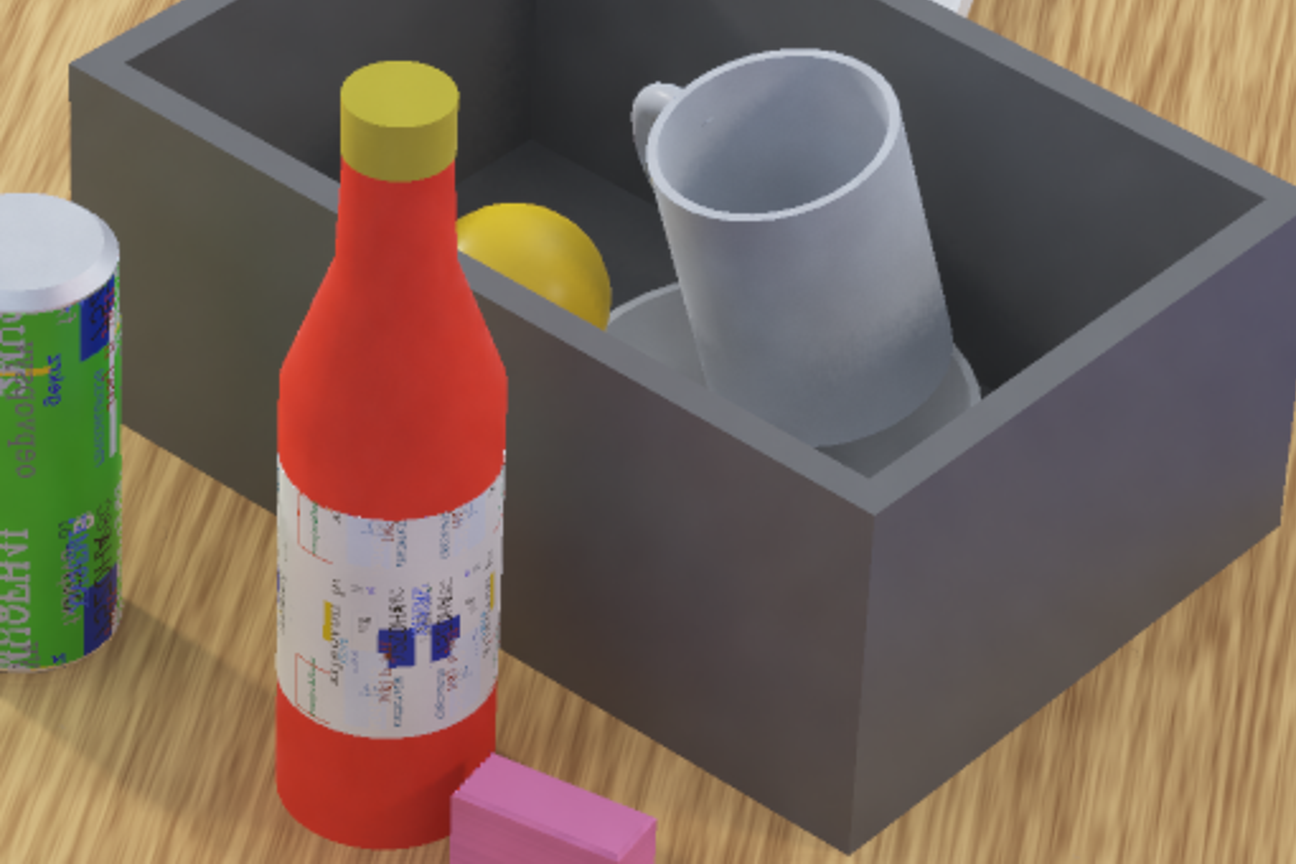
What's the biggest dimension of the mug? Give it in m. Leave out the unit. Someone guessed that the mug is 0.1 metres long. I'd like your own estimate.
0.12

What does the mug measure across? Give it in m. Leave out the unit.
0.07

